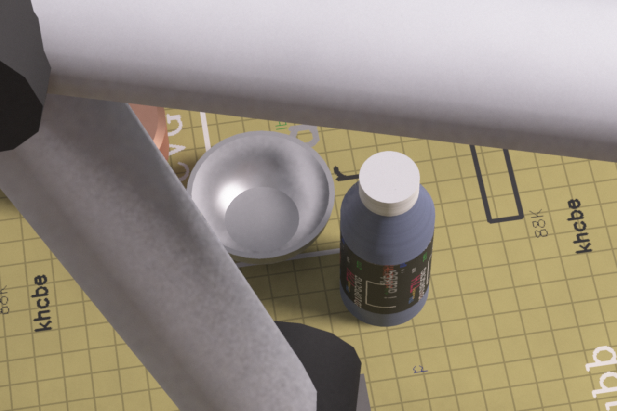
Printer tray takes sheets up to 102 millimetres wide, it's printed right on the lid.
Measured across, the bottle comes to 47 millimetres.
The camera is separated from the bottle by 1022 millimetres.
